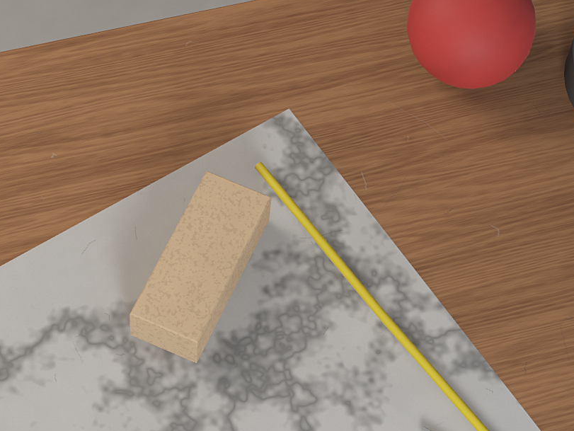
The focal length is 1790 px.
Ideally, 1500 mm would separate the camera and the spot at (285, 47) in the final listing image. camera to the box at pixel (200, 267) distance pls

1044 mm

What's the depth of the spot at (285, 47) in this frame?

1158 mm

